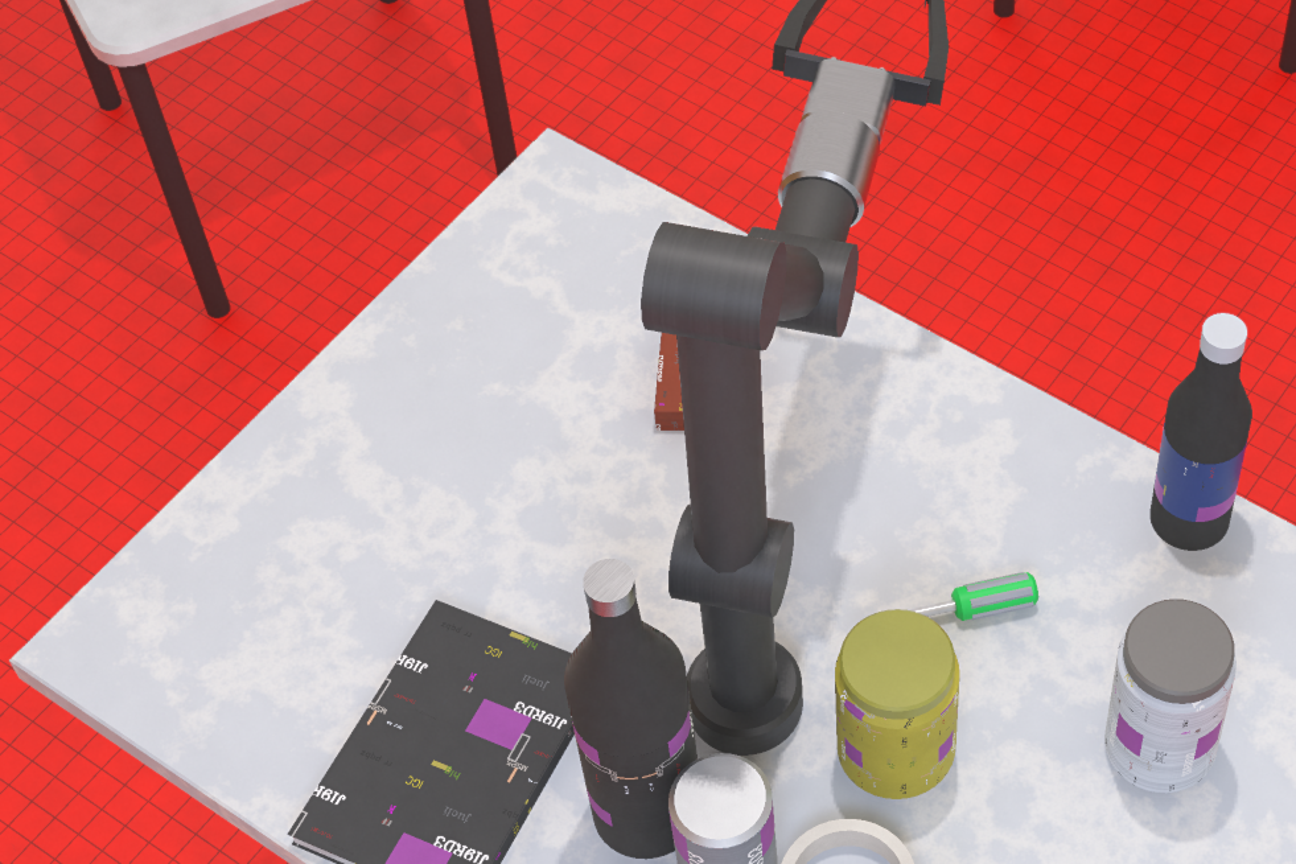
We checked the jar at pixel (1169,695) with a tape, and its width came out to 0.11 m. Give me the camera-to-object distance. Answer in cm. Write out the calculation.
Actual span = 11.0 cm, as given
Edge pixels: (1112, 684), (1226, 707)
Apparent span = √((1226 − 1112)² + (707 − 684)²) = 116 px
Focal length ≈ 2430 px
Depth = focal length × actual span ÷ apparent span = 2430 × 11.0 ÷ 116 = 230.4 cm
